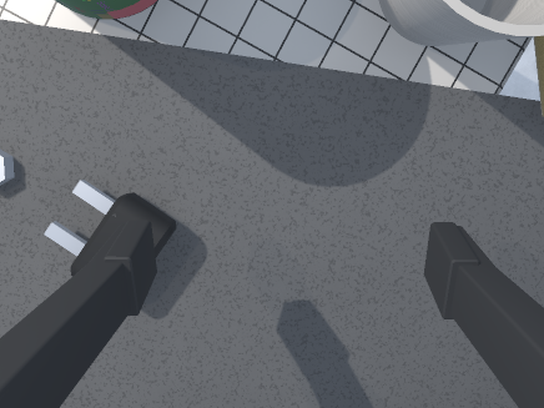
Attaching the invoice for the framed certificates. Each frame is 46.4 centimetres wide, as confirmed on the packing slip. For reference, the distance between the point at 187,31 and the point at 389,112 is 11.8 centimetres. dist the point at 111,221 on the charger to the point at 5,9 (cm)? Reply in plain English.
It comes to 12.7 cm.
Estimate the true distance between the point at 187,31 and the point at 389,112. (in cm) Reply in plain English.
According to the information above, 11.8 cm.
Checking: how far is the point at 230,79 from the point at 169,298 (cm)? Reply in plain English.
I get 12.8 cm.
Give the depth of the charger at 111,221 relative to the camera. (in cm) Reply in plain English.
The depth is 25.5 cm.
